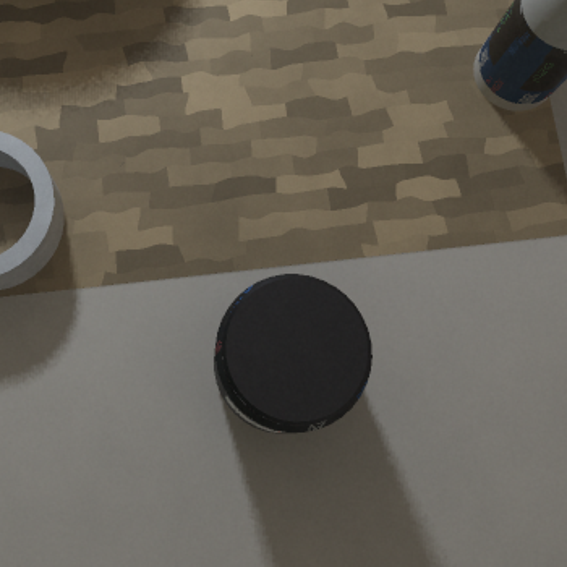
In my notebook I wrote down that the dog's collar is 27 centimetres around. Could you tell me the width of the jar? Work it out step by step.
Depth ≈ 54.5 cm
Edges: (214, 353), (371, 353)
Size in pixels = 371 - 214 = 157 px
Focal length ≈ 980 px
Actual size = depth × size in pixels / focal length = 54.5 × 157 / 980 = 8.7 cm
